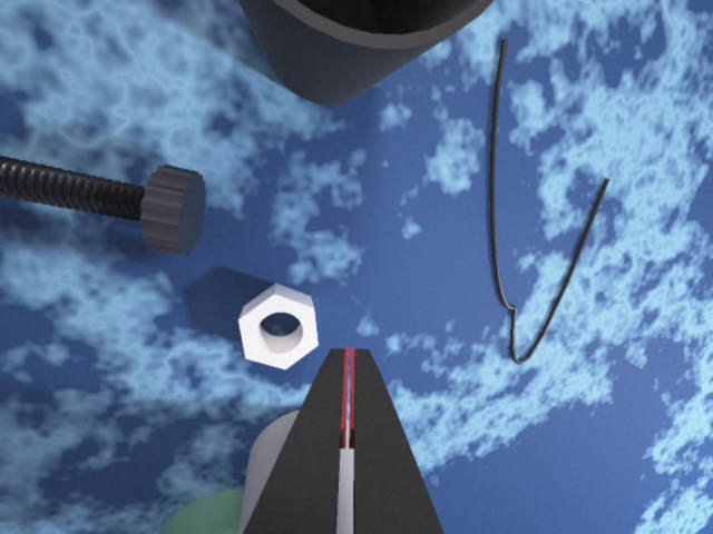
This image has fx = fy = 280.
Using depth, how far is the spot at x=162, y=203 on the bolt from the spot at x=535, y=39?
around 22 centimetres
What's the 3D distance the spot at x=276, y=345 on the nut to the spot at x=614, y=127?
around 27 centimetres
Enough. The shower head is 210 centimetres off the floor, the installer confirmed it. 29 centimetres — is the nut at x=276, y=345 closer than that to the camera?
yes
